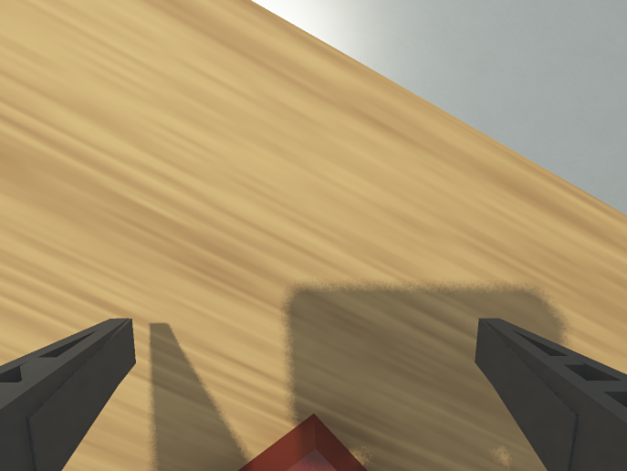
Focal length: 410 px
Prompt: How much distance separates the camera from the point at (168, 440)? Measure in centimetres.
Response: About 12.7 cm.

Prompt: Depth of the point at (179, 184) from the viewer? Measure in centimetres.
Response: About 11.1 cm.

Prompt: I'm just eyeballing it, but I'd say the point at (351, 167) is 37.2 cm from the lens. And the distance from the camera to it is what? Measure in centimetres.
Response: About 11.1 cm.

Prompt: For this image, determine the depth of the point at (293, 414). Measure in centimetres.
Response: About 12.6 cm.

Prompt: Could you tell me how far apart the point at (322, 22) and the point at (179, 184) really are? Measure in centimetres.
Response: About 69.1 cm.

